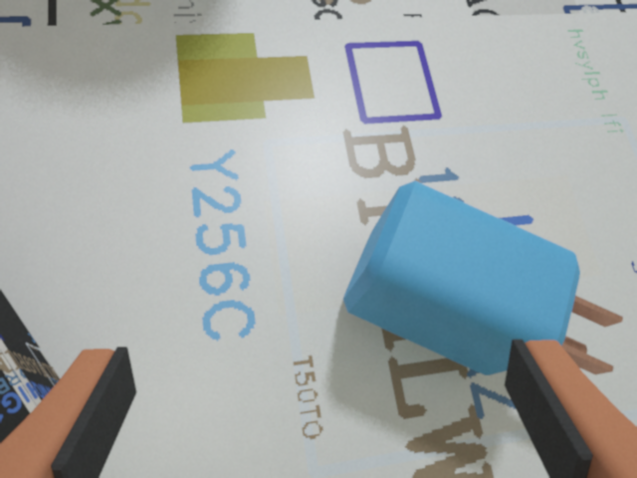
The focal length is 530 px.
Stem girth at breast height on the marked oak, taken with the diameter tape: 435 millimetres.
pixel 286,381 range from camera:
137 millimetres
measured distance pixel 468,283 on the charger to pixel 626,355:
75 millimetres
